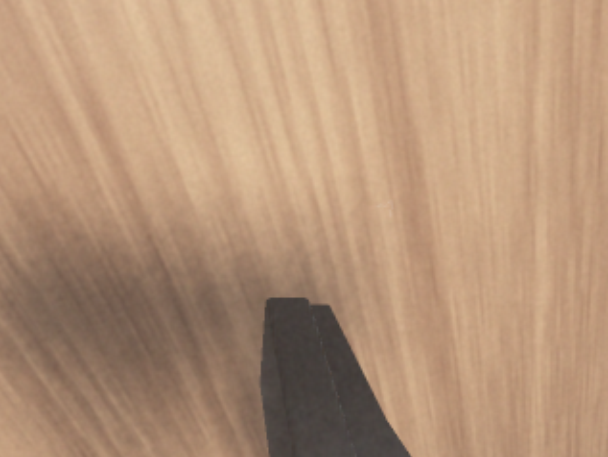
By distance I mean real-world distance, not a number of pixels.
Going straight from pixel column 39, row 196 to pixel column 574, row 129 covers 4.4 inches.
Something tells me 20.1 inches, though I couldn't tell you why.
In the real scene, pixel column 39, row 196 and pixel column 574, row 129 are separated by 4.4 inches, point to point.
